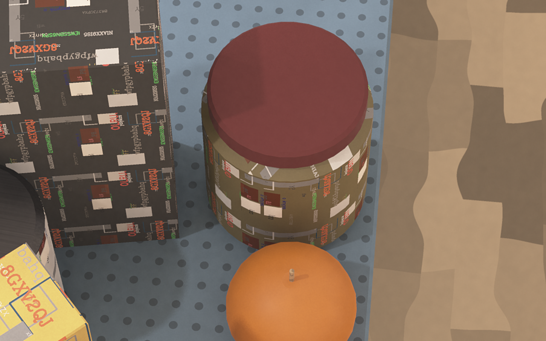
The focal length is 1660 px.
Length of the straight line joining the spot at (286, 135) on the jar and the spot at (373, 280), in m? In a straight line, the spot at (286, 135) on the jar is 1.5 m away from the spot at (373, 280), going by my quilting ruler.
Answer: The 3D distance between the spot at (286, 135) on the jar and the spot at (373, 280) comes to 1.5 m.
